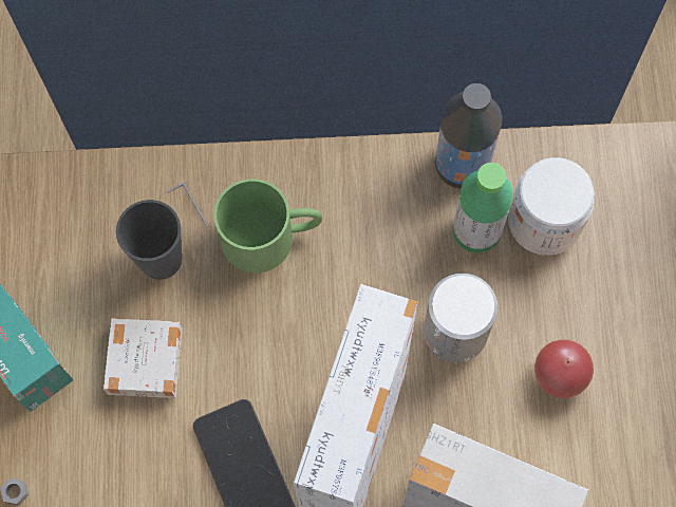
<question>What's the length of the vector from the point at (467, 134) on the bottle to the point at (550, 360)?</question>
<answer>0.26 m.</answer>
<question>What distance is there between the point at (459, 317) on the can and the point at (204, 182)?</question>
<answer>0.37 m.</answer>
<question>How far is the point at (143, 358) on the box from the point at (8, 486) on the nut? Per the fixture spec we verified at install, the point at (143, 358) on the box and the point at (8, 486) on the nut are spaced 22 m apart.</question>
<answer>It looks closer to 0.2 m, so I'd double-check that 22 m.</answer>
